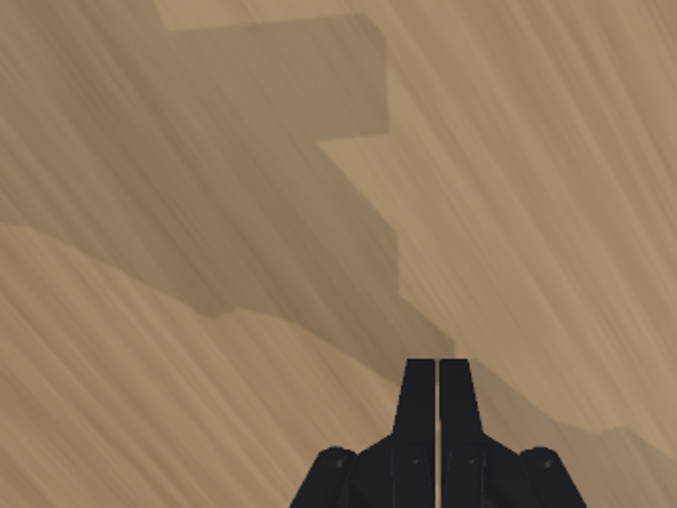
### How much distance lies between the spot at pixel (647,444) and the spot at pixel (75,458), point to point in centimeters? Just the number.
15.3

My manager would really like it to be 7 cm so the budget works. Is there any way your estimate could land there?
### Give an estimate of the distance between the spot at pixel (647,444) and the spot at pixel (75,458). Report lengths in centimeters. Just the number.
15.3

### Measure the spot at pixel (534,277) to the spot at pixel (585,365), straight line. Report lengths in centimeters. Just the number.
3

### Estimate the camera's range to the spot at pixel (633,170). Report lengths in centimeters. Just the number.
15.7

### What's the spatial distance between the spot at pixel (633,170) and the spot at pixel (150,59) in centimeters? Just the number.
11.8

